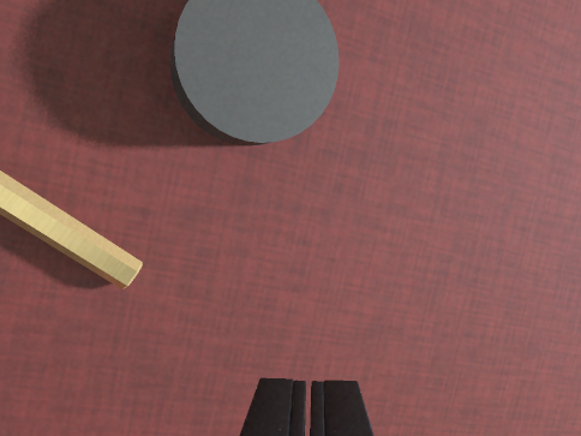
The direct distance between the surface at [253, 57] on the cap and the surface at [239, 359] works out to 3.5 inches.
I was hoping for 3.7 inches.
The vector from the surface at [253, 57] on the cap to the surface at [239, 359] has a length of 3.5 inches.
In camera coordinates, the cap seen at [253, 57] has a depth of 5.2 inches.
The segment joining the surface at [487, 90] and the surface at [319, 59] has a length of 2.7 inches.
